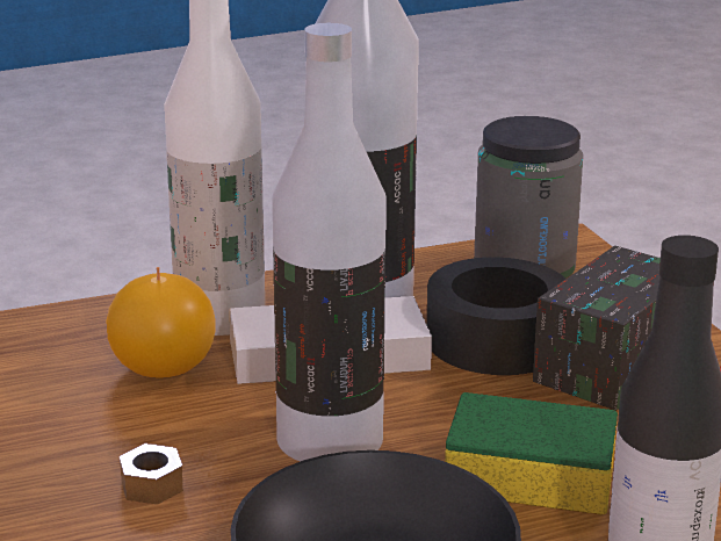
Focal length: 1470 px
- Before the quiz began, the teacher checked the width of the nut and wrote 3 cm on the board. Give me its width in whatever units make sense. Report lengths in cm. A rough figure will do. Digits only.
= 3
